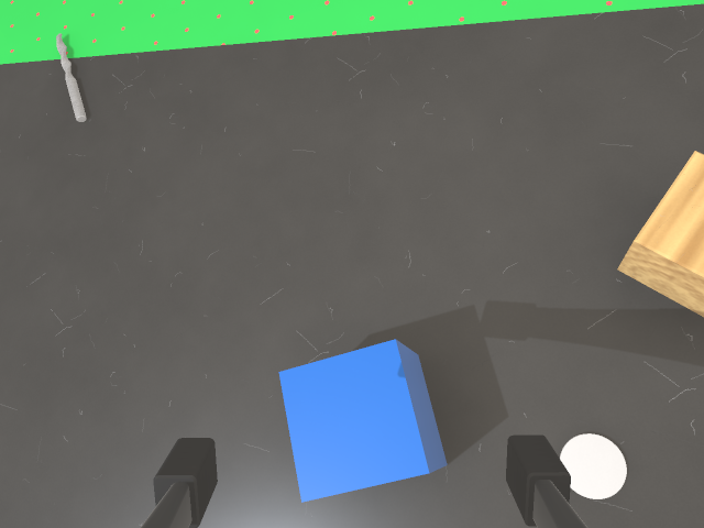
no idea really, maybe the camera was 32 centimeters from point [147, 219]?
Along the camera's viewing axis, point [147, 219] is 33 centimeters out.
